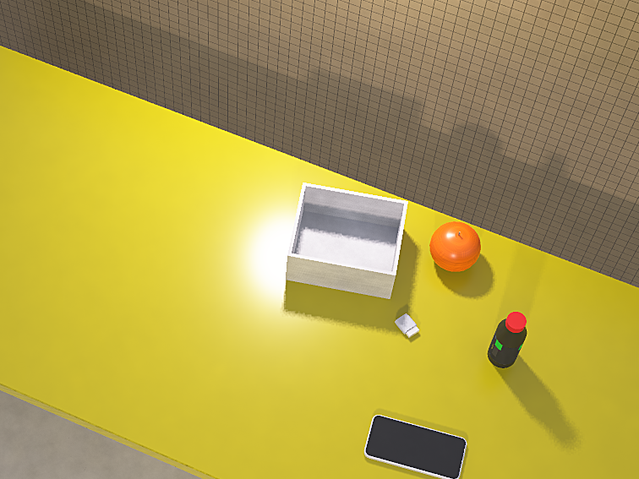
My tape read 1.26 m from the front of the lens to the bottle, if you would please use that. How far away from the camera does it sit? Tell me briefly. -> It's 1.26 m away.
